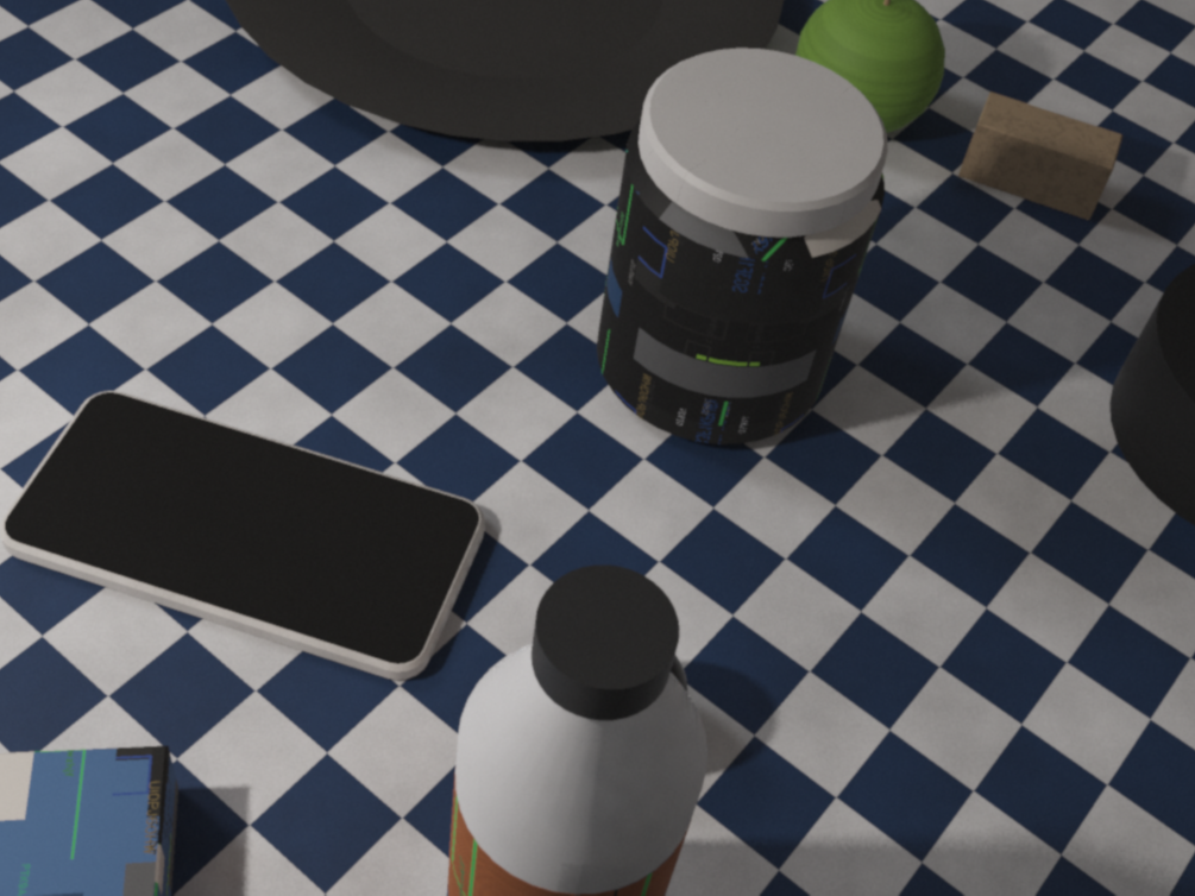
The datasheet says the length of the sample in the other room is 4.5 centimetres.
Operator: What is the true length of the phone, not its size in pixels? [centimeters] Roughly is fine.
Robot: Roughly 15 centimetres
